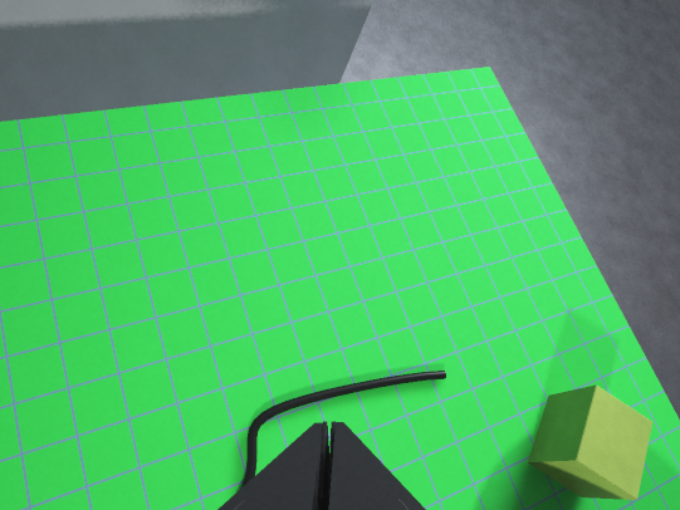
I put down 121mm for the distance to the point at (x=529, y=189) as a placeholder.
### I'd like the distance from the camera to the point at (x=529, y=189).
The depth is 470mm.

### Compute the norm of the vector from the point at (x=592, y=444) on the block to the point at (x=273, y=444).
Around 201mm.

